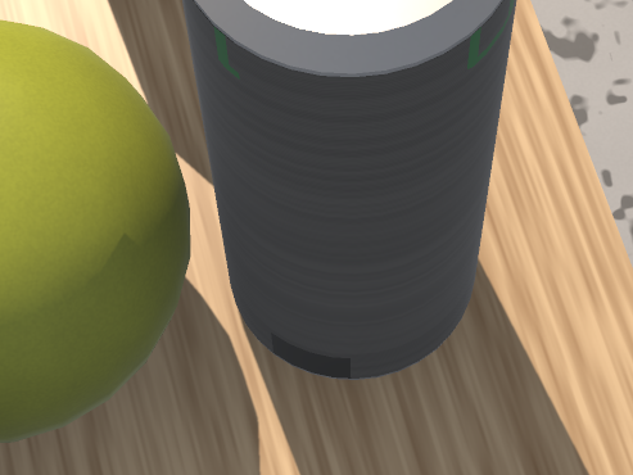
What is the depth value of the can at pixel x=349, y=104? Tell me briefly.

About 26 cm.

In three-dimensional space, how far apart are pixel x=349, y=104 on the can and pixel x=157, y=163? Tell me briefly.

Somewhere around 7.8 cm.

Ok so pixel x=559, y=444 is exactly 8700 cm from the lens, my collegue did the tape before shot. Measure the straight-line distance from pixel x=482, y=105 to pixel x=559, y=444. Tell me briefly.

roughly 10.7 cm

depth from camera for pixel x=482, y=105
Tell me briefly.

That's 28.2 cm.

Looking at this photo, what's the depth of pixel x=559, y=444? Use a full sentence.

Roughly 36.3 cm. The 8700 cm figure must have the wrong number or unit.

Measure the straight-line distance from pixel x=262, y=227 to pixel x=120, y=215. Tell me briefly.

About 2.7 cm, straight-line.

